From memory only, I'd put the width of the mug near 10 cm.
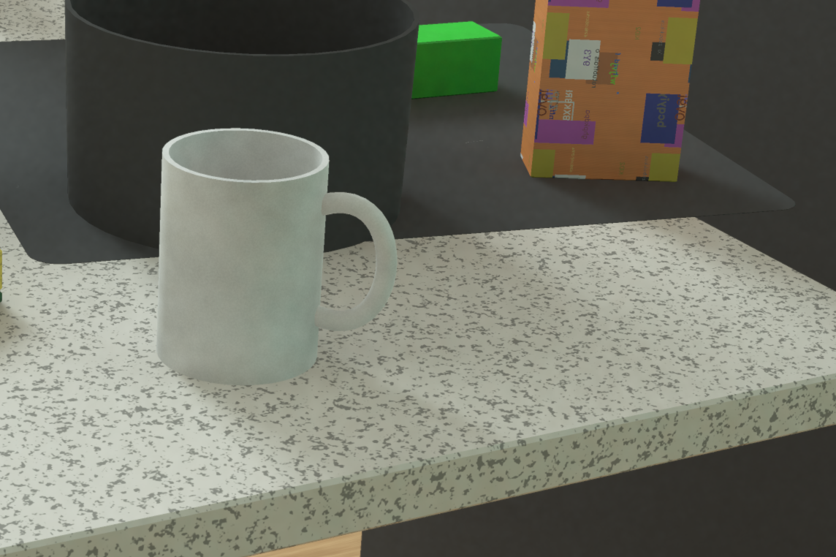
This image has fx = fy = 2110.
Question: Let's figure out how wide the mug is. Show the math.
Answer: Distance from the camera ≈ 99.6 cm
Edges: (159, 254), (397, 261)
Apparent size = sqrt((397 - 159)^2 + (261 - 254)^2) = 238 px
True size = distance from the camera * apparent size / focal length = 99.6 * 238 / 2110 = 11.2 cm
